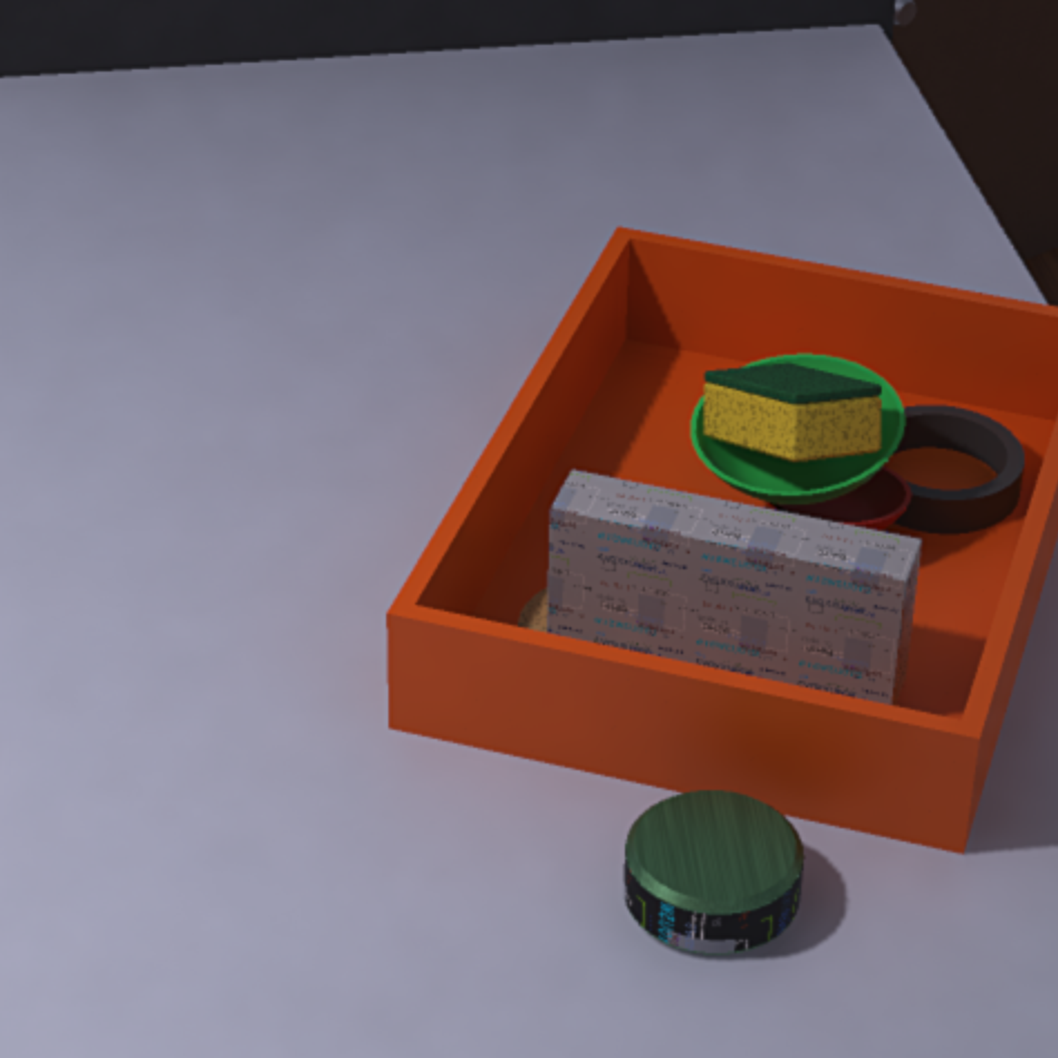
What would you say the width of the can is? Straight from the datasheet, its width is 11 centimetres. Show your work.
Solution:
True span = 11.0 cm (as stated)
Answer: 11.0 cm
